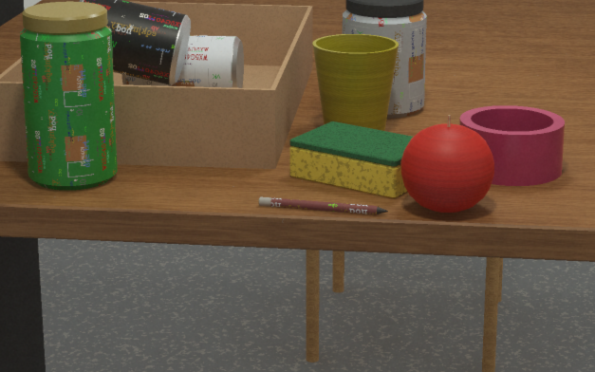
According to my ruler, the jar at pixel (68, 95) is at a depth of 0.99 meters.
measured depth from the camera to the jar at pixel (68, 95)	0.99 meters
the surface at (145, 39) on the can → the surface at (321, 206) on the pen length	0.27 meters
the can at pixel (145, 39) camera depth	1.157 meters
